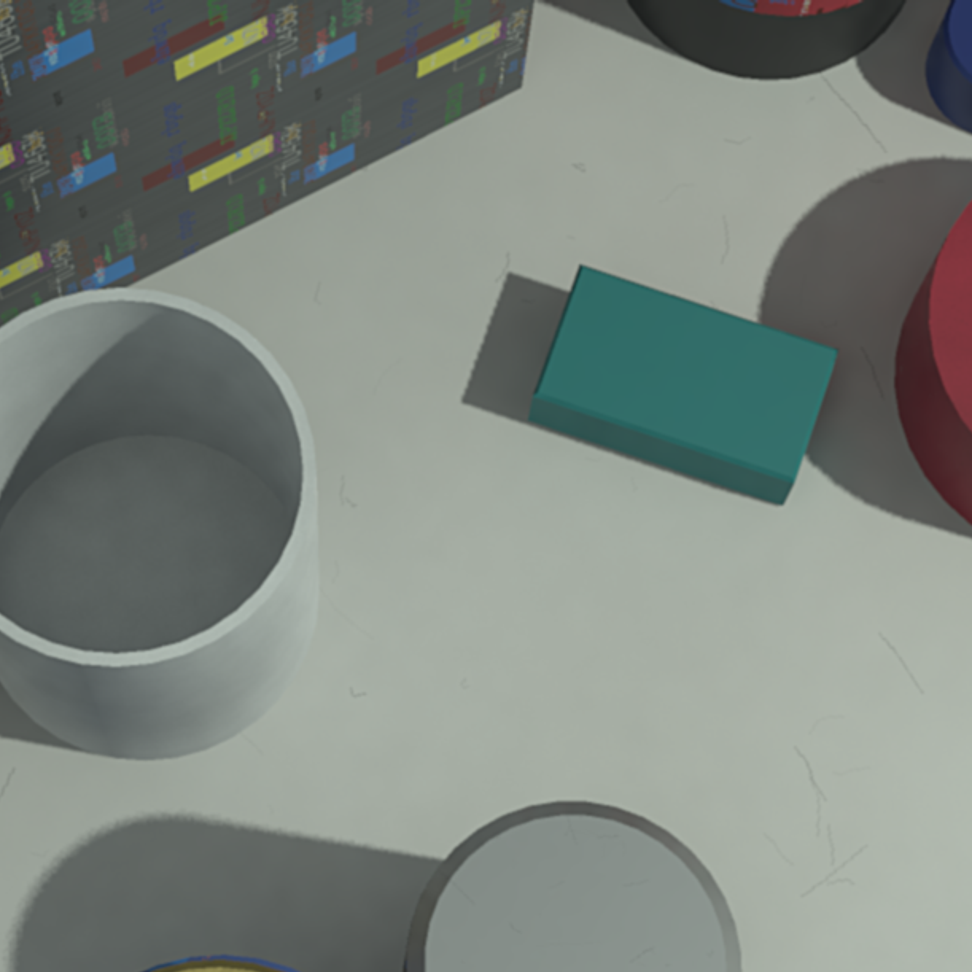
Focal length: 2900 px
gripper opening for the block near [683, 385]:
4.3 cm.
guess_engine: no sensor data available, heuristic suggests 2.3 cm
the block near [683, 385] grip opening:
4.3 cm.
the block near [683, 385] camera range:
75.8 cm.
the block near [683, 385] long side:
7.1 cm.
